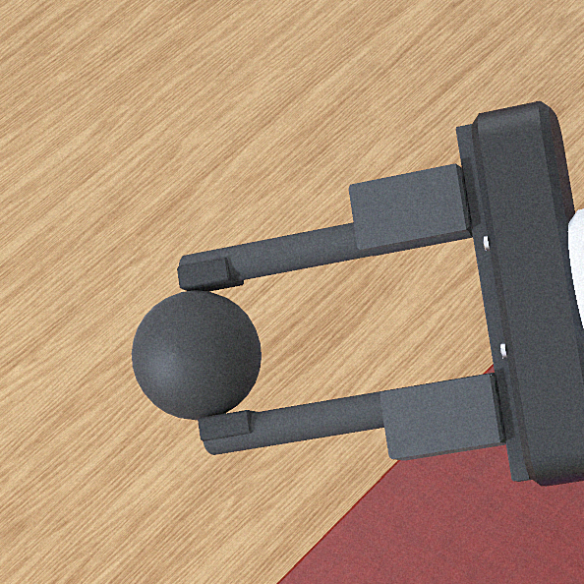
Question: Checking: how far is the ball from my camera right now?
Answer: Around 659 mm.

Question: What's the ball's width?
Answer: Approximately 42 mm.

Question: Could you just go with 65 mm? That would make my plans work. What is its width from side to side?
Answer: It's about 42 mm across.

